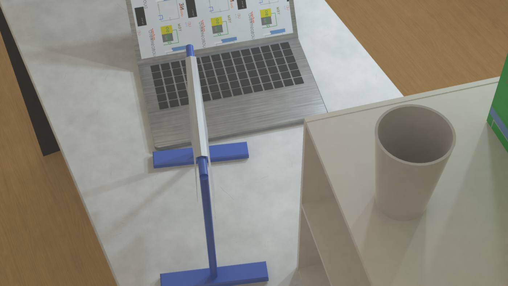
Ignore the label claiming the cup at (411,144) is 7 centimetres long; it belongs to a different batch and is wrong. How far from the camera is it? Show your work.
Real size ≈ 12.5 cm
Edge pixels: (380, 210), (428, 107)
Size in the image = √((428 - 380)² + (210 - 107)²) = 114 px
Focal length ≈ 800 px
Depth = focal length · real size / size in the image = 800 · 12.5 / 114 = 87.7 cm
